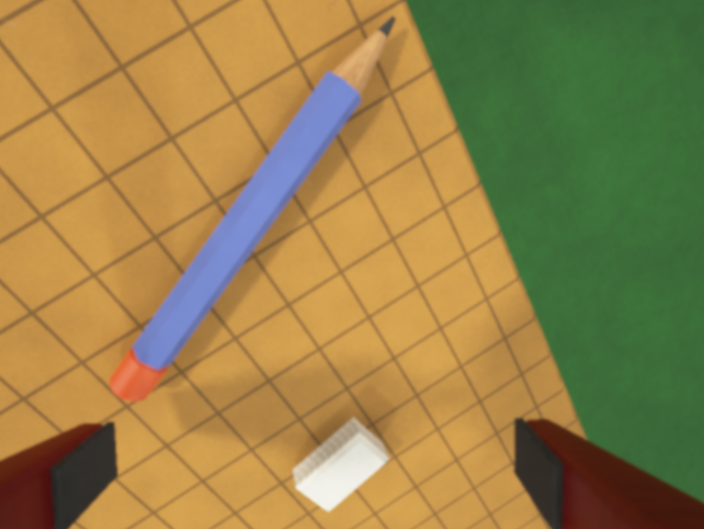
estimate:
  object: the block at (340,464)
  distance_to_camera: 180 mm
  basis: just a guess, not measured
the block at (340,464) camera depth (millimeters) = 139
